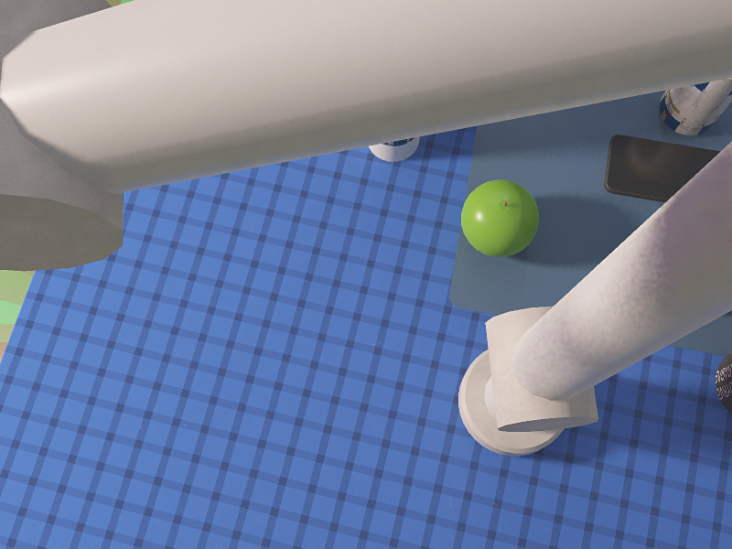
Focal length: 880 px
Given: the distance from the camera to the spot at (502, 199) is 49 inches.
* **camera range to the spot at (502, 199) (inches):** 49
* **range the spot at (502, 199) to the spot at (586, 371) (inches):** 17.8
